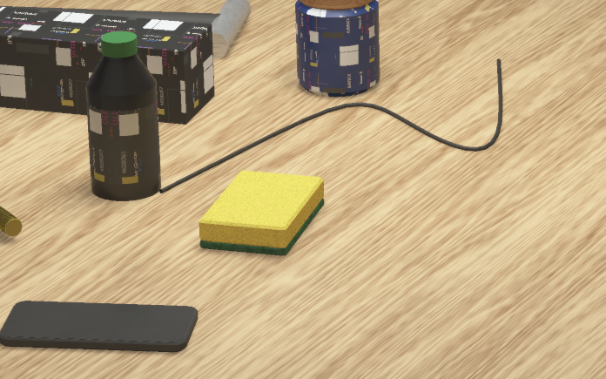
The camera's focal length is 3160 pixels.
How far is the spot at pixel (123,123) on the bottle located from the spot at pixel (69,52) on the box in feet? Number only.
0.7
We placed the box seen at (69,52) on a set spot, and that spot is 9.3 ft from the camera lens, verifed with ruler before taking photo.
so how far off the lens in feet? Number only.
9.3
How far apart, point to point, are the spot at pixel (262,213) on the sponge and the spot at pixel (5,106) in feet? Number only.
1.3
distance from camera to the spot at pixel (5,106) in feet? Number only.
9.4
